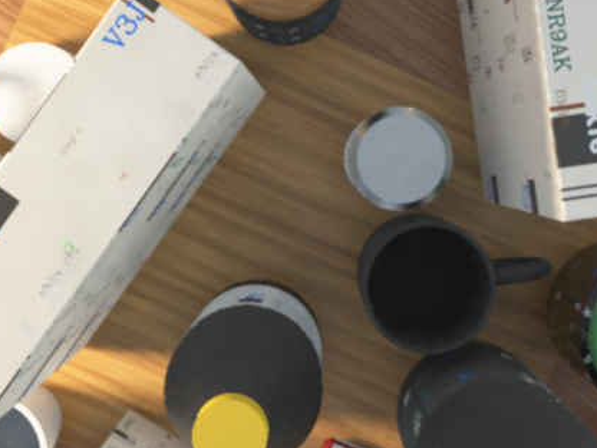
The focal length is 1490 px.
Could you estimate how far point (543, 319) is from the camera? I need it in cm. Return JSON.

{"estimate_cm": 89.3}

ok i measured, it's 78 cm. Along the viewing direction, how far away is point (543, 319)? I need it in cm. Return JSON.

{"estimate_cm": 78}

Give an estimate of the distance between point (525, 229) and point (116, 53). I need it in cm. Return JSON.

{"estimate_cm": 32.9}

